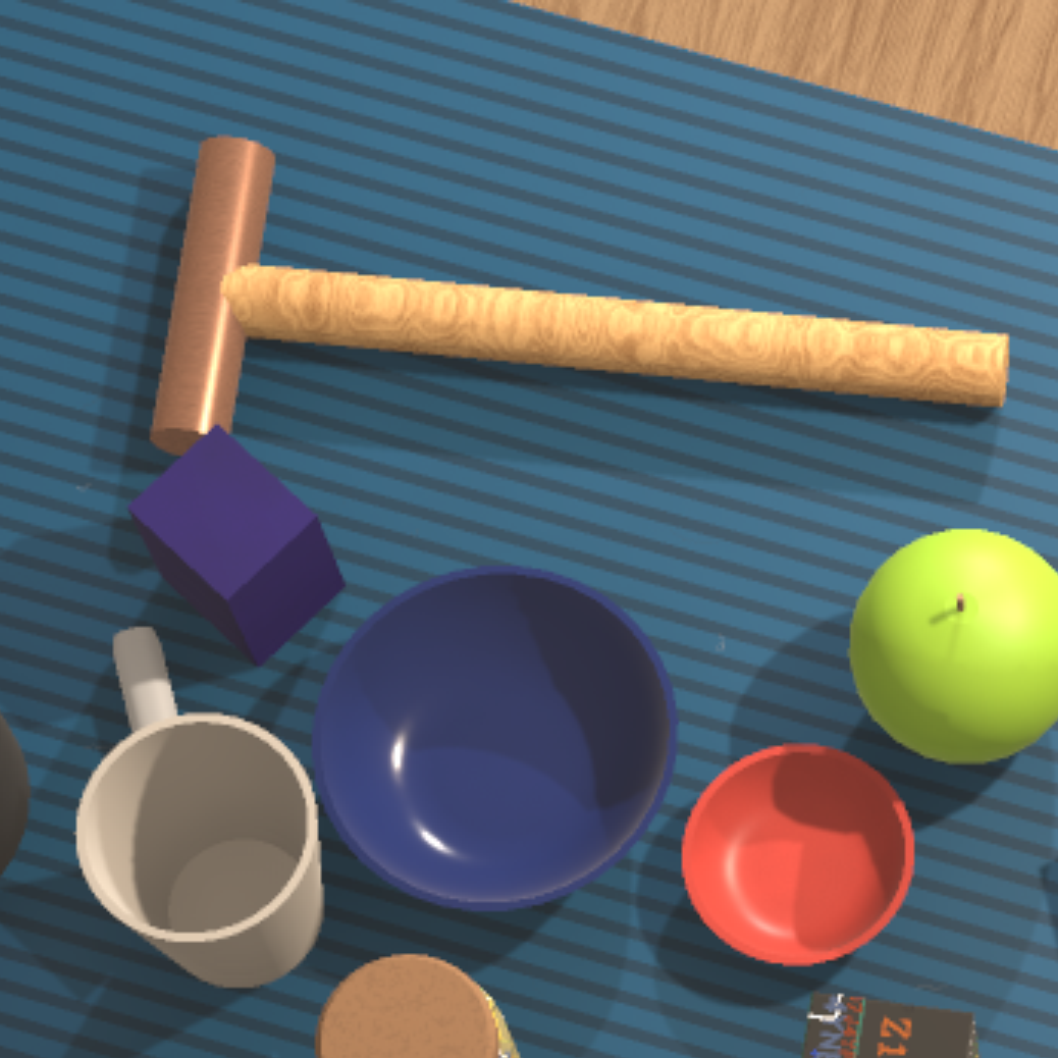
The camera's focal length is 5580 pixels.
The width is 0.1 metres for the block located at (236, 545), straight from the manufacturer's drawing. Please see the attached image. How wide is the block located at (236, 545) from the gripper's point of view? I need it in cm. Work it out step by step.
True size = 10.0 cm, as given
Answer: 10.0 cm
